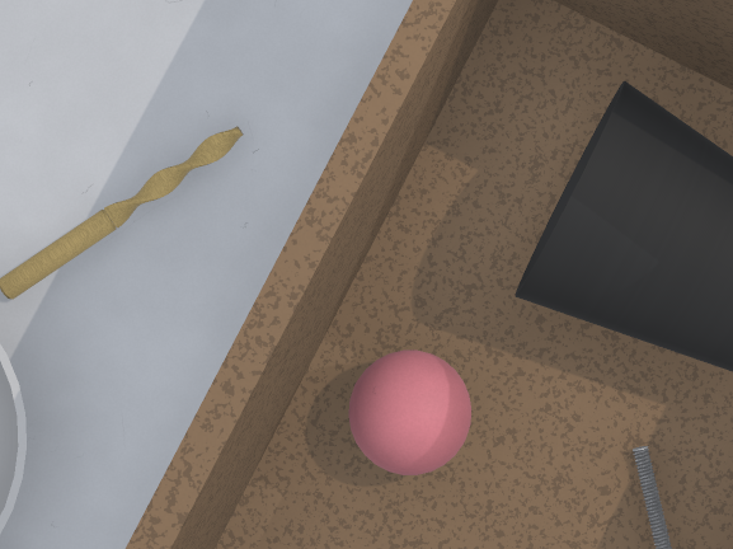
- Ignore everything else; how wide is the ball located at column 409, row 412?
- Maybe 42 millimeters.
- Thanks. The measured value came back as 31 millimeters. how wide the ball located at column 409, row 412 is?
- It's 31 millimeters.
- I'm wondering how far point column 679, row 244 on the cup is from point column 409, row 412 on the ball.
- 81 millimeters
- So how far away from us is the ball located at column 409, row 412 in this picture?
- Depth: 389 millimeters.
